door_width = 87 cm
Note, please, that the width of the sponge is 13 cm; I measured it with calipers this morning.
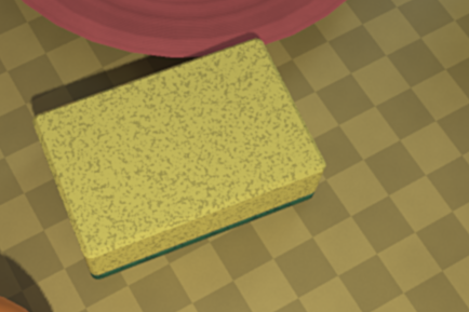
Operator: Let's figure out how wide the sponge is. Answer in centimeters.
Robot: 13 cm.
